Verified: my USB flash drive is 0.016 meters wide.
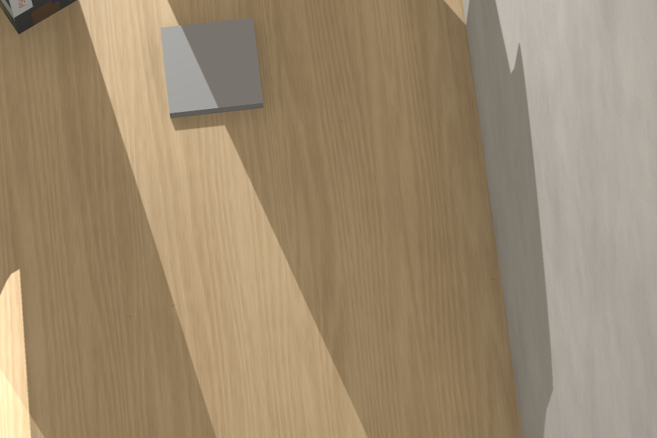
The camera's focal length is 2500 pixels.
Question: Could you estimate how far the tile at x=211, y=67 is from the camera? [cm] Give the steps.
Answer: True span ≈ 4.7 cm
Edges: (165, 72), (258, 62)
Apparent span = sqrt((258 - 165)^2 + (72 - 62)^2) = 94 px
Distance = focal length * true span / apparent span = 2500 * 4.7 / 94 = 125.0 cm
